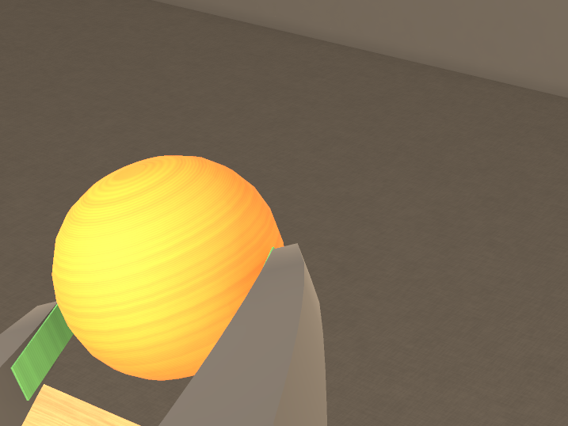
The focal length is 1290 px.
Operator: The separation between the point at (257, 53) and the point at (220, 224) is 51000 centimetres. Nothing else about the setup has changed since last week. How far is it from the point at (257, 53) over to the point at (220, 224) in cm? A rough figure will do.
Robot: It looks closer to 388 centimetres, so I'd double-check that 51000 centimetres.
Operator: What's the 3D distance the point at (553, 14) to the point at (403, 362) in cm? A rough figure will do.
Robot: Estimated: 167 centimetres.
